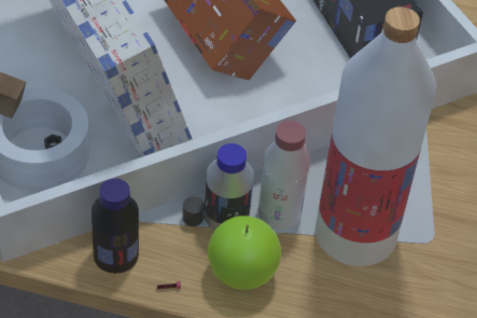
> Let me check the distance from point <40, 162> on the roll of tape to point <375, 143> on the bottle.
About 36.7 cm.
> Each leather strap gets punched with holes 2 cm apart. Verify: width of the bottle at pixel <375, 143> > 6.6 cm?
Yes.
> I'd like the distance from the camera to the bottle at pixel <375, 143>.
About 115.6 cm.
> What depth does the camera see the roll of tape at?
About 131.1 cm.
